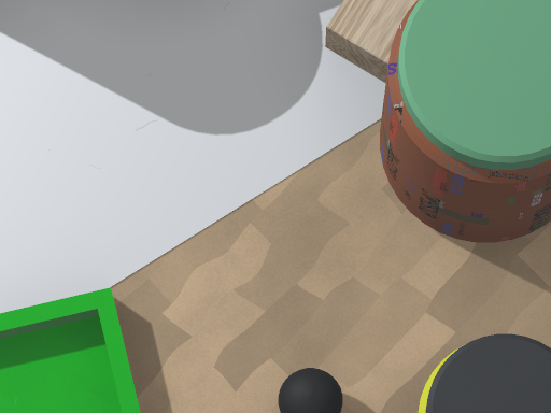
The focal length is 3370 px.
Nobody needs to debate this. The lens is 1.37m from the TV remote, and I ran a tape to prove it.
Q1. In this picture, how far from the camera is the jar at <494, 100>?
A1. 1.25m.

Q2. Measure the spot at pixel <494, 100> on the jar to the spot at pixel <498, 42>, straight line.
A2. 0.02m.

